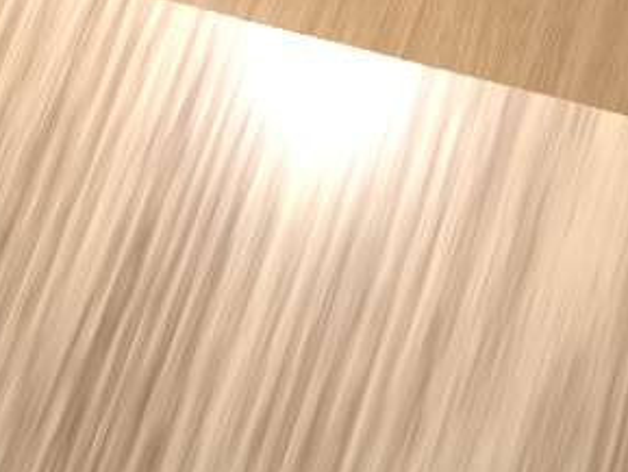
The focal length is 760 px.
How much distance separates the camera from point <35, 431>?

In camera coordinates, point <35, 431> has a depth of 34 cm.

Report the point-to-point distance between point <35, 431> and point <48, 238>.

Going straight from point <35, 431> to point <48, 238> covers 9.7 cm.

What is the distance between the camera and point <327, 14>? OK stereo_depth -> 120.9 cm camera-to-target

The range from the camera to point <327, 14> is 120.9 cm.

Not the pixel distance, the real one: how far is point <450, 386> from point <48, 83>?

Straight-line distance, point <450, 386> to point <48, 83>: 25.5 cm.

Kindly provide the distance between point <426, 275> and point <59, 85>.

A straight line from point <426, 275> to point <59, 85> would be 21.2 cm long.

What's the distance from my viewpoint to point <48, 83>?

Point <48, 83> sits 39.7 cm from the camera.

